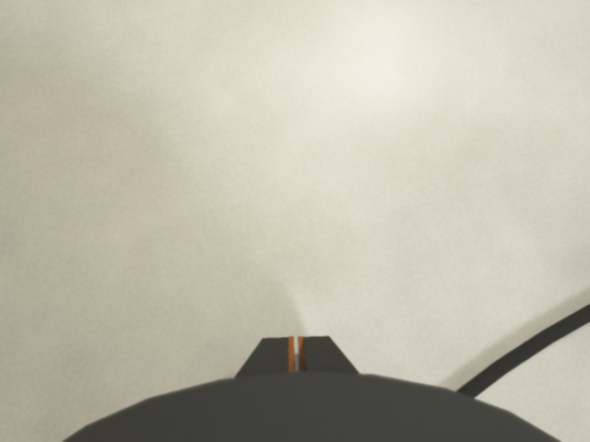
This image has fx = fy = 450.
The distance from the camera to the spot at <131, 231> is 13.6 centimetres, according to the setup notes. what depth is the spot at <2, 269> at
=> 13.2 centimetres
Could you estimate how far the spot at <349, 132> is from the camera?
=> 14.6 centimetres
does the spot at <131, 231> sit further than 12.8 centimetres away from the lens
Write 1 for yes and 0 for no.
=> 1
